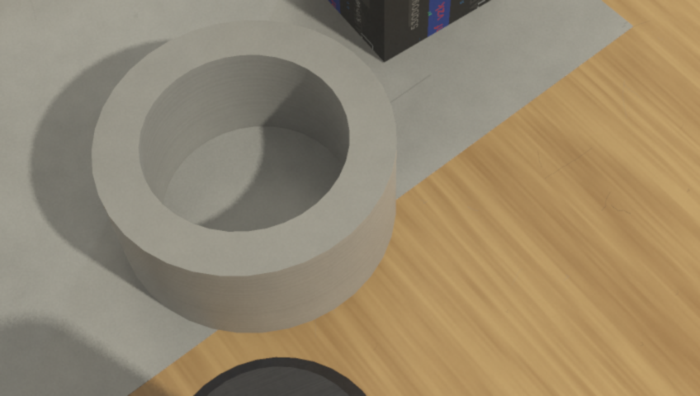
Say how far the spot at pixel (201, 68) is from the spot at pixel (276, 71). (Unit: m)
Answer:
0.029 m
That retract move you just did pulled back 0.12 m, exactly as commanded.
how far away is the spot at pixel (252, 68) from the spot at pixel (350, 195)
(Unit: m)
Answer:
0.073 m
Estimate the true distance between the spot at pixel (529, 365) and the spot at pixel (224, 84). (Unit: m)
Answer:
0.158 m
